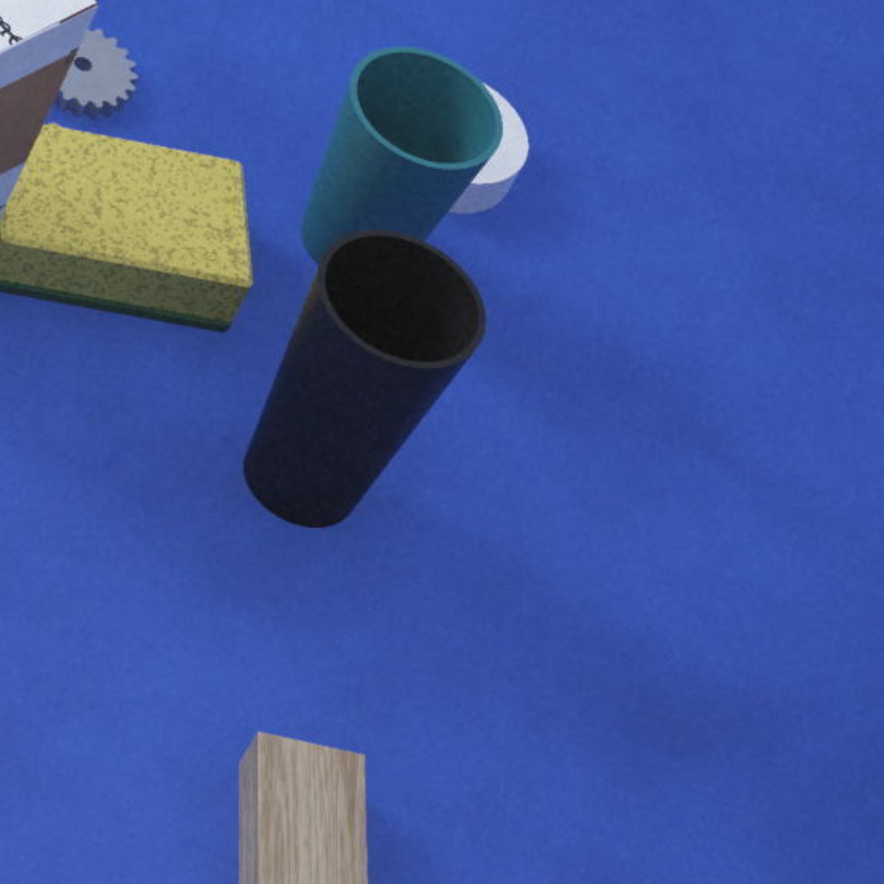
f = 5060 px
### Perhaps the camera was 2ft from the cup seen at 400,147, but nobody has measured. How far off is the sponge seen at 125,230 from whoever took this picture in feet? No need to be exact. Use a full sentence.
The camera sees the sponge seen at 125,230 at a depth of 7ft.

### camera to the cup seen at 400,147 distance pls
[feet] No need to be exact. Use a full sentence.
The distance between the lens and the cup seen at 400,147 is 7ft.

